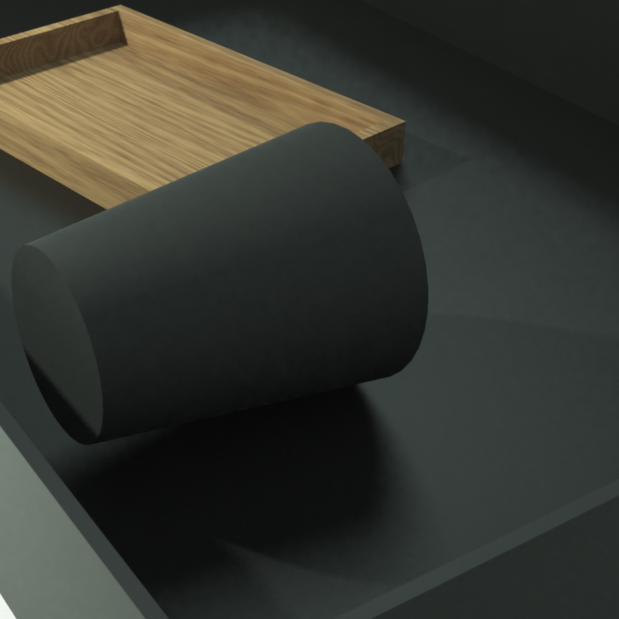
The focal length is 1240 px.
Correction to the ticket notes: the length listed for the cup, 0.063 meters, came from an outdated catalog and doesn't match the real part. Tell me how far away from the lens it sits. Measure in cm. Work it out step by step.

True size ≈ 13.2 cm
Edges: (17, 325), (418, 234)
Size in the image = sqrt((418 - 17)^2 + (325 - 234)^2) = 411 px
Distance = focal length * true size / size in the image = 1240 * 13.2 / 411 = 39.8 cm
